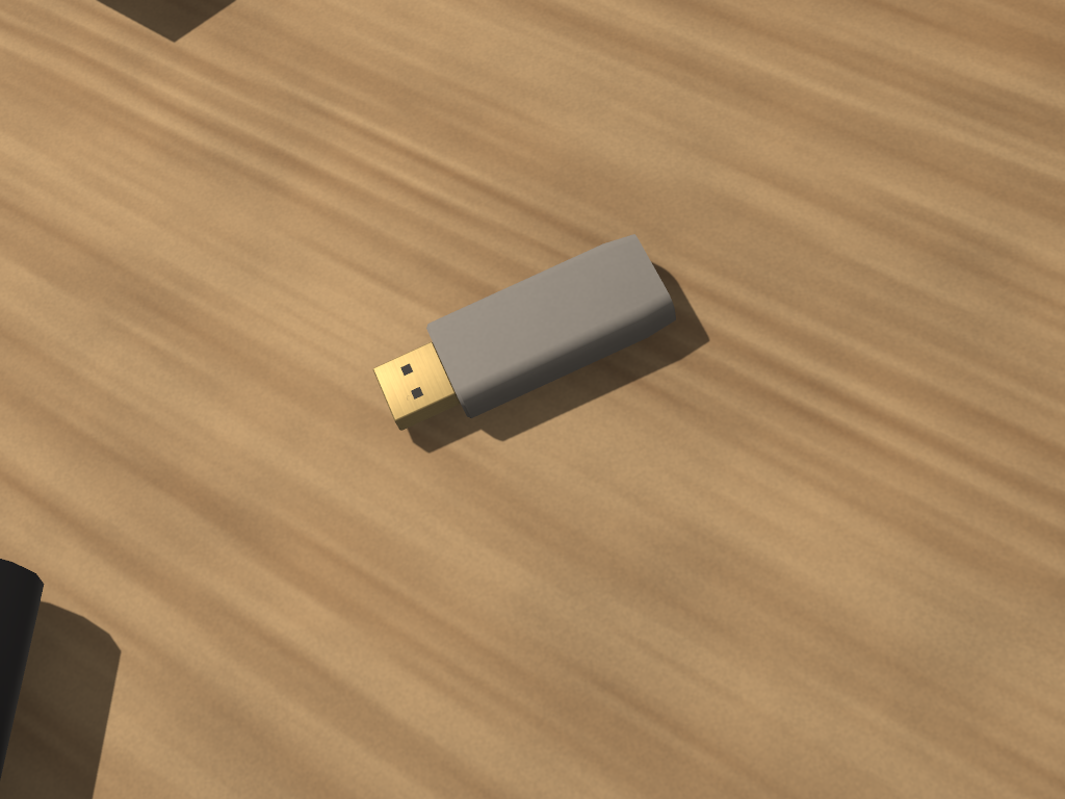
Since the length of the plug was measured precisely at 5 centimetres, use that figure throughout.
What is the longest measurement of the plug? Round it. 5 centimetres
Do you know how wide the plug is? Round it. 2 centimetres
